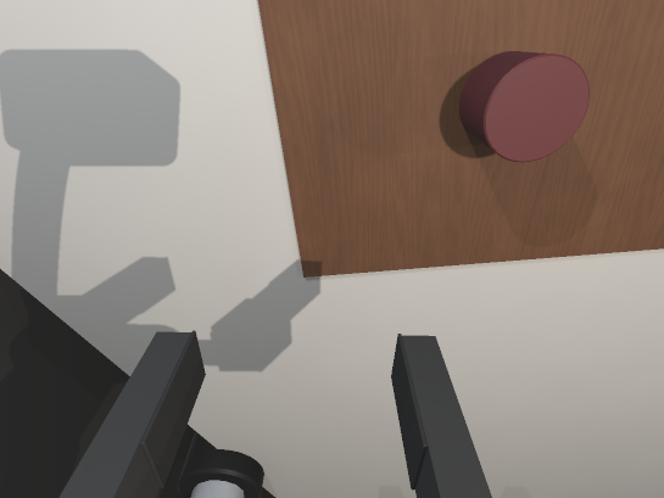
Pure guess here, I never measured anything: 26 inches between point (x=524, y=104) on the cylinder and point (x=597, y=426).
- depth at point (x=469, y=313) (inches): 11
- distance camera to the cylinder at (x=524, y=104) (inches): 7
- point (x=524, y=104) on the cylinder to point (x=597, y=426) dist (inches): 14
